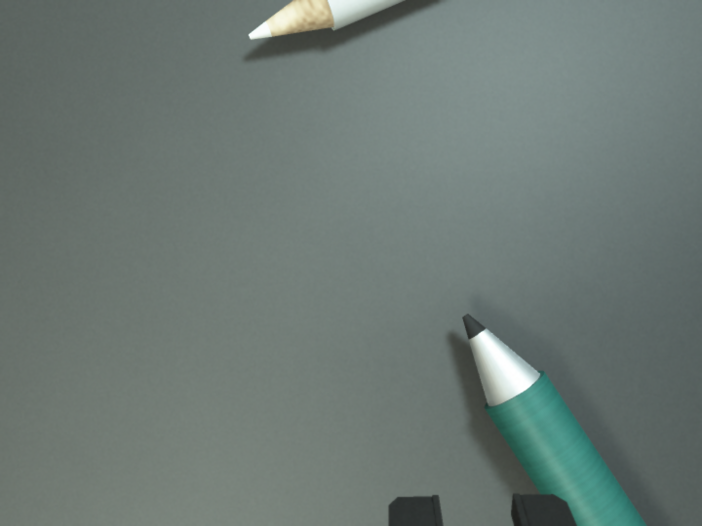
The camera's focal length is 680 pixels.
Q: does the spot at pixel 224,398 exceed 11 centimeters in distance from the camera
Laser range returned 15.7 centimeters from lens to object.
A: yep
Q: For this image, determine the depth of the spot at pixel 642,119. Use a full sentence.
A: The spot at pixel 642,119 sits 16.6 centimeters from the camera.
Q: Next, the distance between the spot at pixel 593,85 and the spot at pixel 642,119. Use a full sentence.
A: The direct distance between the spot at pixel 593,85 and the spot at pixel 642,119 works out to 1.4 centimeters.
